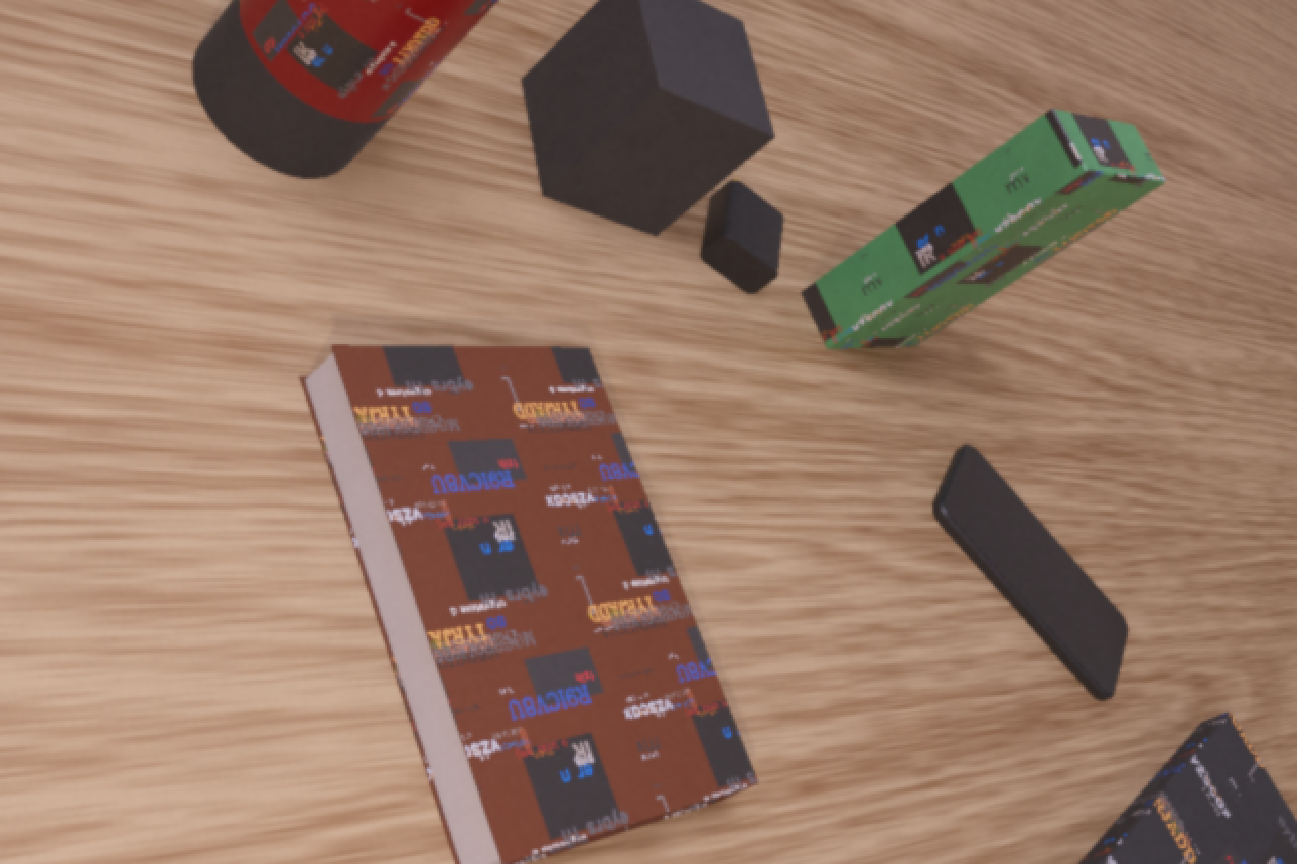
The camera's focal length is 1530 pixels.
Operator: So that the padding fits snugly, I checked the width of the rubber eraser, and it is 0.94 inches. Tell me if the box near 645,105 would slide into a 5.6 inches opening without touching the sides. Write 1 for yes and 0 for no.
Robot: 1
